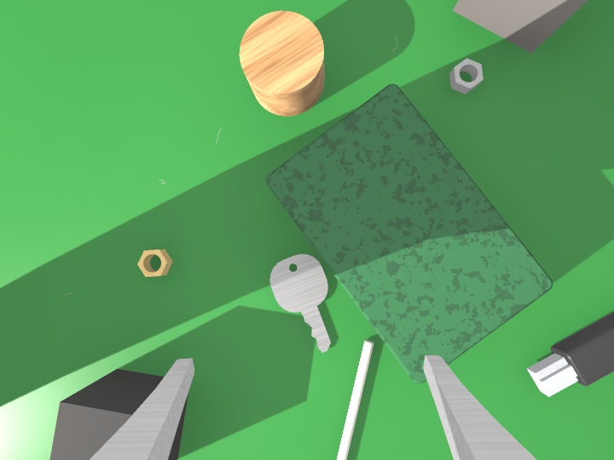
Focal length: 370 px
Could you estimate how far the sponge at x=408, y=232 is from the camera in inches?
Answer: 5.7 in
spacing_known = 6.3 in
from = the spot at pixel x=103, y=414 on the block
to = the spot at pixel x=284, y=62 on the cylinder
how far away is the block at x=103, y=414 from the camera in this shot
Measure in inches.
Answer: 5.6 in
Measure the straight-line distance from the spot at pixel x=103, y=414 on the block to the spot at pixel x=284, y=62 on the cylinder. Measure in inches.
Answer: 6.3 in
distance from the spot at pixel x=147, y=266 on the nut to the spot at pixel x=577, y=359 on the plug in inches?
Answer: 7.9 in
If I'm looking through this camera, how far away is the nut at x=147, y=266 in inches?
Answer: 7.1 in
